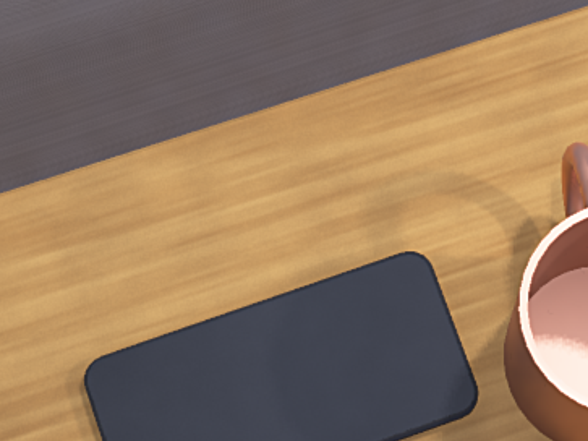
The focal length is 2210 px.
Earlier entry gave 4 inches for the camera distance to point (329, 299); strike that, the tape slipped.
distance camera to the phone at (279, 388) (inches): 36.1
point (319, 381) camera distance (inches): 36.1
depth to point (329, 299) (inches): 36.5
